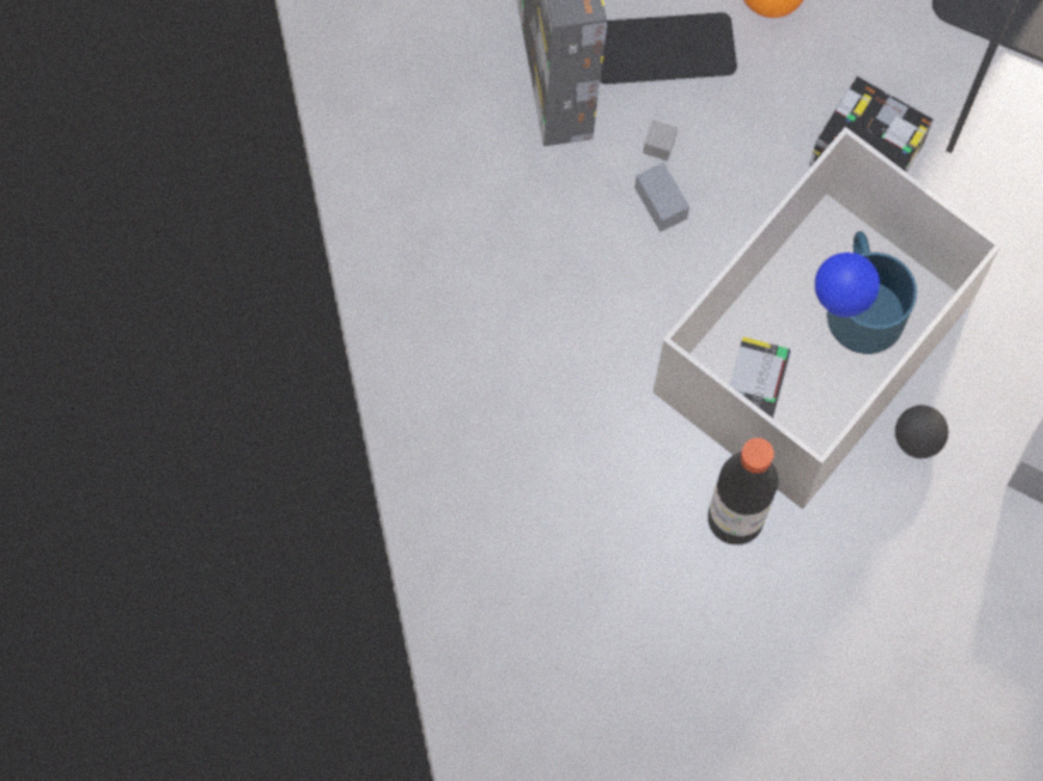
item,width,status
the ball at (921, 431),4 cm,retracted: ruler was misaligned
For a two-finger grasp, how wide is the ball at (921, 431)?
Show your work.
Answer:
Distance ≈ 298.4 cm
Edges: (894, 432), (947, 432)
Size in pixels = 947 - 894 = 53 px
Focal length ≈ 2890 px
Real size = distance * size in pixels / focal length = 298.4 * 53 / 2890 = 5.5 cm
